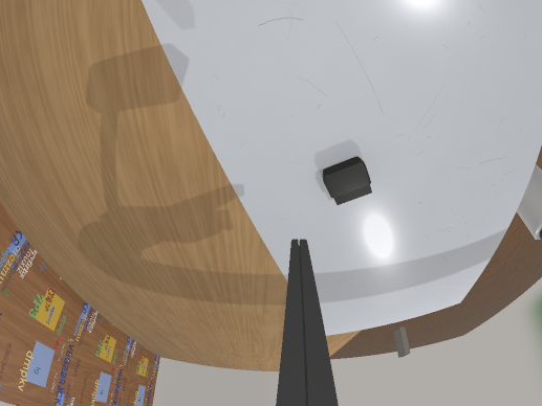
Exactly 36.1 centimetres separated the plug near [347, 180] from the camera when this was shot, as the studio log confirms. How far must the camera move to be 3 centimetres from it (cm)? 33.1 centimetres
